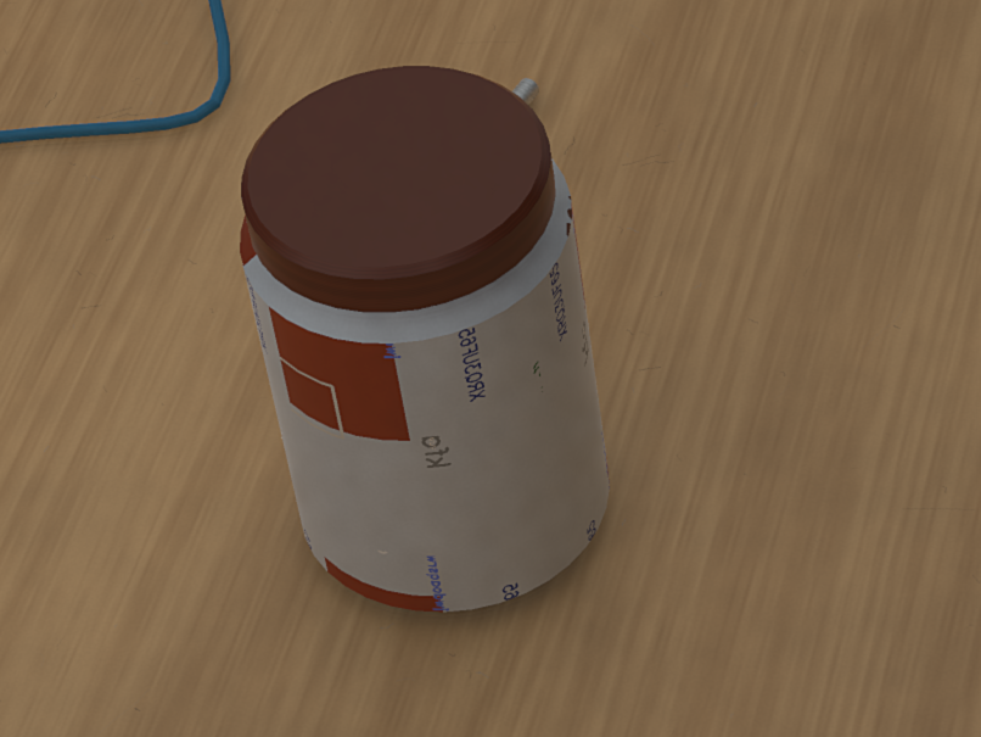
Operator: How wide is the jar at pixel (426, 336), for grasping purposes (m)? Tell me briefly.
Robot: About 0.079 metres across.
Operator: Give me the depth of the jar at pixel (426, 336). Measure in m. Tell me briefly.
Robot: 0.837 metres from the camera.
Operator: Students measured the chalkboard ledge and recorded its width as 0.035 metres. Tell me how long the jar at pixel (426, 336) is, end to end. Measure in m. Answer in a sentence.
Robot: It's about 0.139 metres long.
